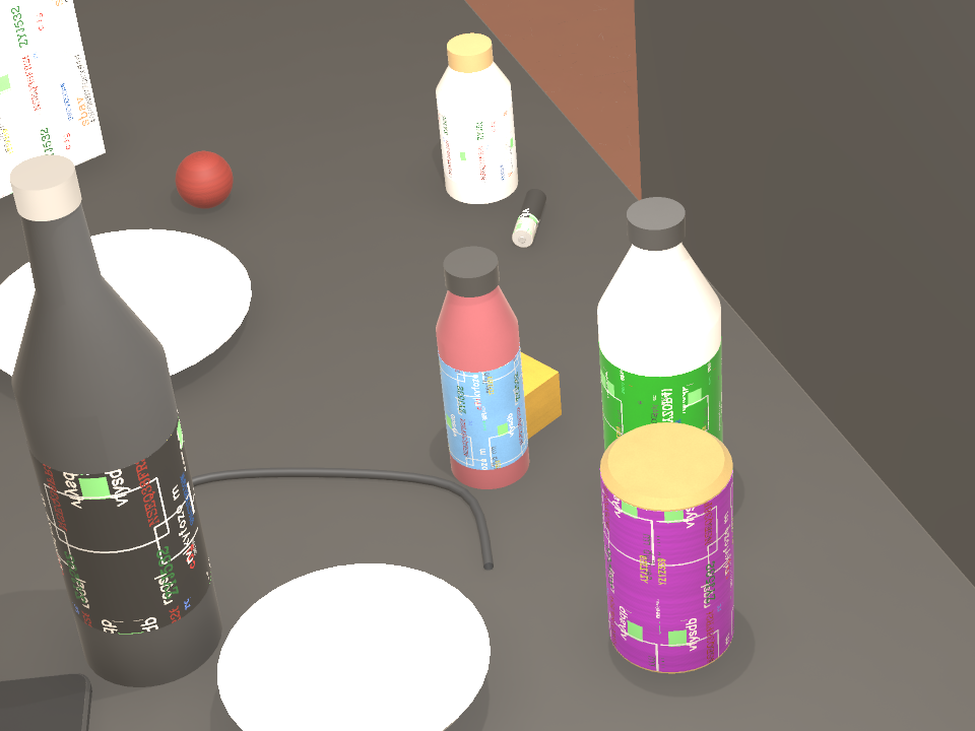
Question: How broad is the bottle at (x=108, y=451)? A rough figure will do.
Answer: Around 7 centimeters

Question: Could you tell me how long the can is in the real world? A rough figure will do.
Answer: Around 13 centimeters

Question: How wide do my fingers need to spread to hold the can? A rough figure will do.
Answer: Around 6 centimeters

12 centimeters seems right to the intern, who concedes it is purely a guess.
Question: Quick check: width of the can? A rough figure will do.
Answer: Around 6 centimeters

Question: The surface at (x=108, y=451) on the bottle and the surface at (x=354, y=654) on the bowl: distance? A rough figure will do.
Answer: Around 19 centimeters

